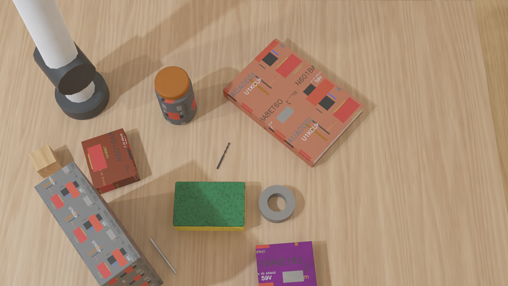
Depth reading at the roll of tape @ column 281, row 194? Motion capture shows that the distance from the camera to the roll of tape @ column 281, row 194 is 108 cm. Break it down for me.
Distance ≈ 108.0 cm (given)
There's nothing to calculate: the depth is 108.0 cm.
